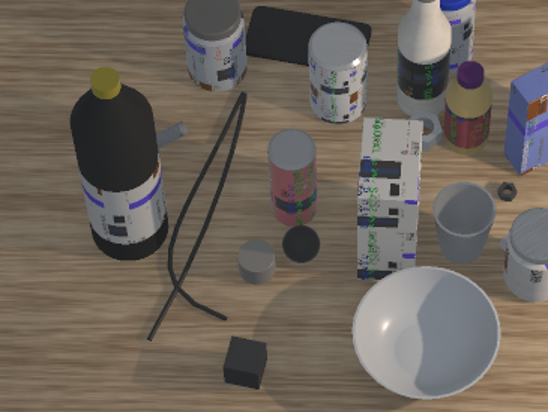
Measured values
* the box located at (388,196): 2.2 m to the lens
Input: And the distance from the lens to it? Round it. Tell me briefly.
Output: Depth: 2.2 m.
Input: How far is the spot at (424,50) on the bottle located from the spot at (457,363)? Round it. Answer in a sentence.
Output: I get 0.3 m.
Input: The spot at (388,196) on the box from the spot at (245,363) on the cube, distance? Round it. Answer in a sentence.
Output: It comes to 0.2 m.
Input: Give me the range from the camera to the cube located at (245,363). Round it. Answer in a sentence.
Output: That's 2.3 m.
